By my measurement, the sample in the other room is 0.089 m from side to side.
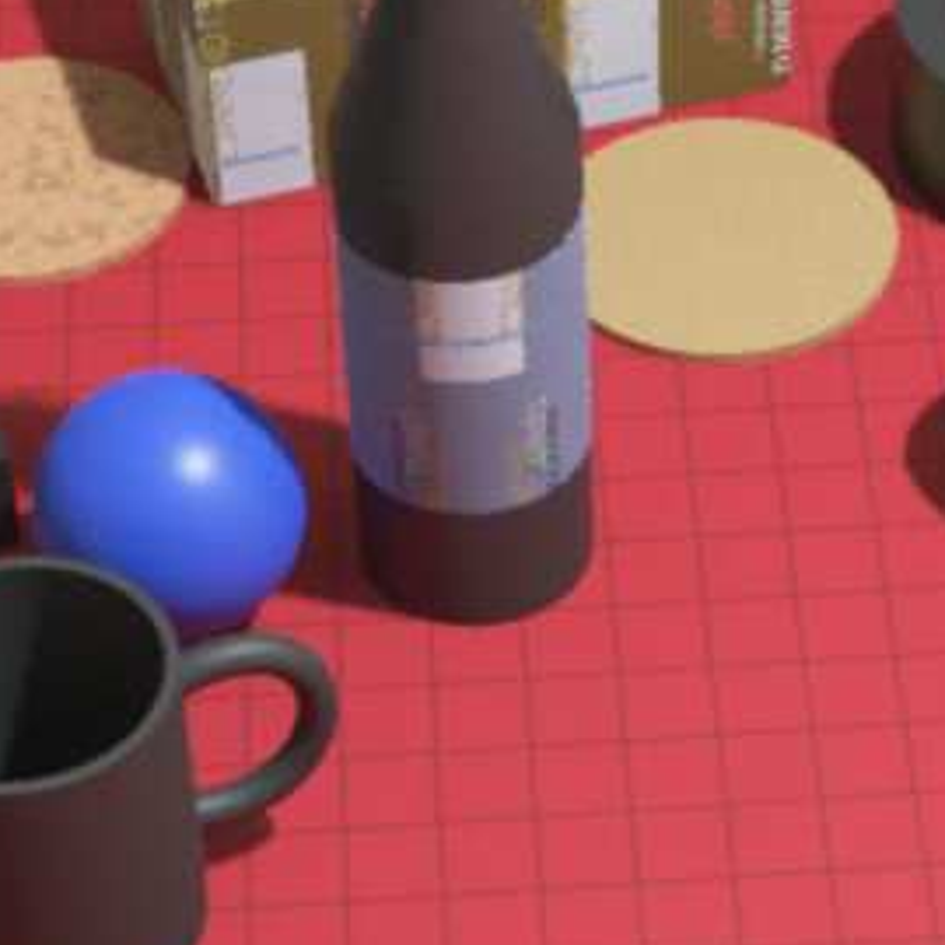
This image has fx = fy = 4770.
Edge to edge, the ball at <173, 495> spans 0.065 m.
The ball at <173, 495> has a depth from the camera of 1.14 m.
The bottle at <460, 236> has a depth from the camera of 1.1 m.
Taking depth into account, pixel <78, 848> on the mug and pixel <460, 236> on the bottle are 0.166 m apart.
